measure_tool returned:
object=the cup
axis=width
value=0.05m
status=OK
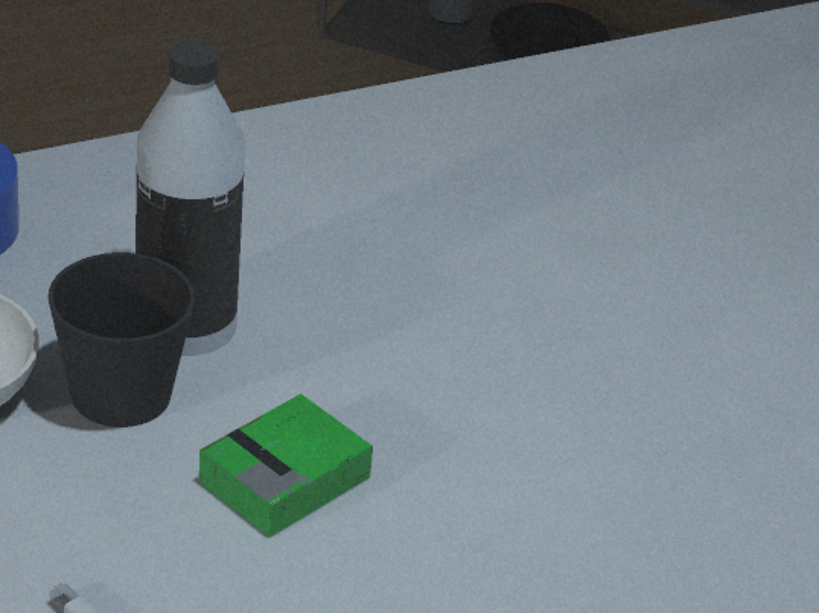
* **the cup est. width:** 0.05m
